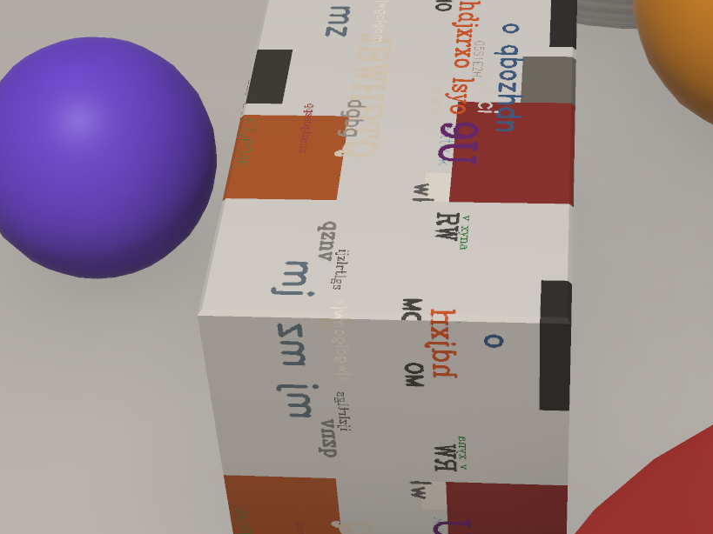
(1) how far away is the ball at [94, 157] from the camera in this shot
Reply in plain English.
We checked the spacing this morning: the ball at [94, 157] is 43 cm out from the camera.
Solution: Depth: 43 cm.
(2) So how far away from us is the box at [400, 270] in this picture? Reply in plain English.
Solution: The depth is 35.1 cm.
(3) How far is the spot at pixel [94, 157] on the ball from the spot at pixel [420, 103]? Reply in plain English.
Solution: Straight line: 8.4 cm.
